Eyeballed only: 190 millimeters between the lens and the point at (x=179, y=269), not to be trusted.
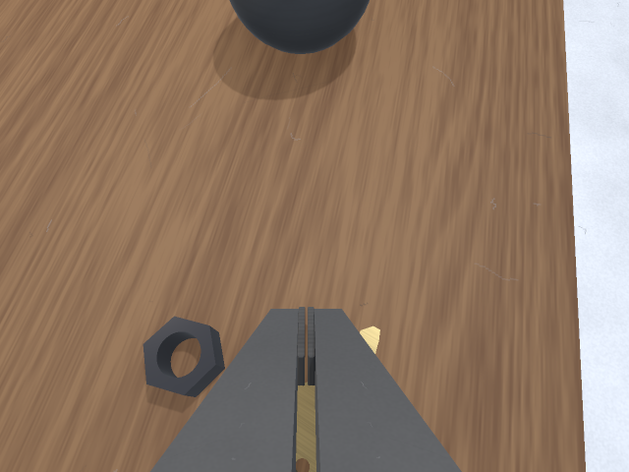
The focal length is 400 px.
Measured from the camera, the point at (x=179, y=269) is 134 millimeters away.
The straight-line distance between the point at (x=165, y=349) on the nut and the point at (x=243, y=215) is 50 millimeters.
